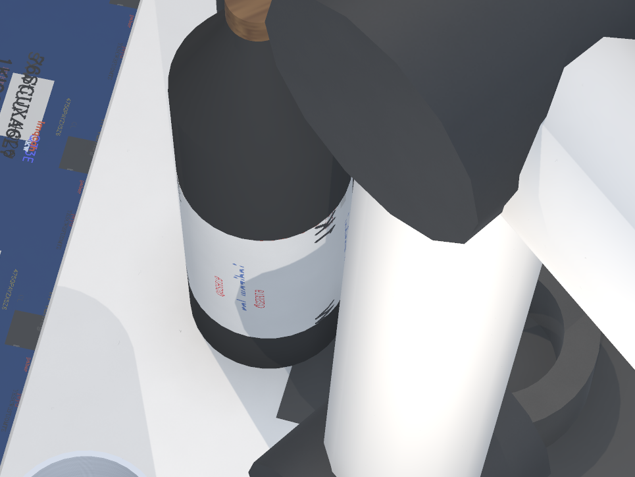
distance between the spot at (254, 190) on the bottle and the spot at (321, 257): 98 mm
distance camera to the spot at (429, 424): 1010 mm
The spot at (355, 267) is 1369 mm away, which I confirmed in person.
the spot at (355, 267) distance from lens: 1369 mm
